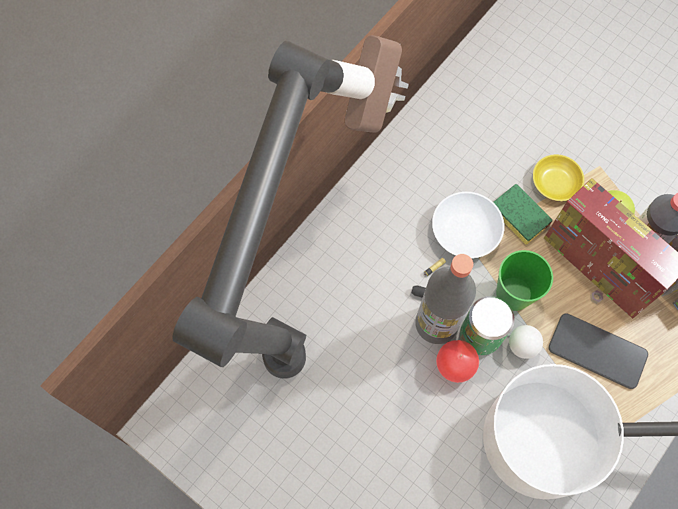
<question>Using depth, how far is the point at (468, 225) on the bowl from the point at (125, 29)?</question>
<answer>I'd say 1.55 m.</answer>
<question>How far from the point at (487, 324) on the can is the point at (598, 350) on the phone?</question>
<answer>Straight line: 0.23 m.</answer>
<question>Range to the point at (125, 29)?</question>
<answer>It's 2.63 m away.</answer>
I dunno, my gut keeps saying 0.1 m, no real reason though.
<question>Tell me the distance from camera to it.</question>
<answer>The depth is 2.63 m.</answer>
